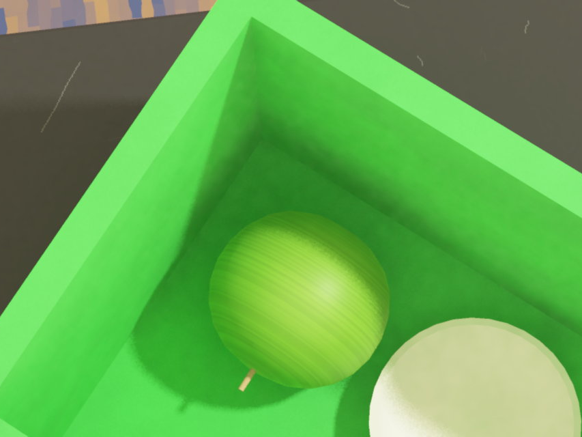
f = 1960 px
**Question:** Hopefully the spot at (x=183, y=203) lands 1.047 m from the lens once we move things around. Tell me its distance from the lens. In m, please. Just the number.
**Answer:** 0.803

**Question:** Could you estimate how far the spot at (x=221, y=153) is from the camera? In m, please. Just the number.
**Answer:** 0.816

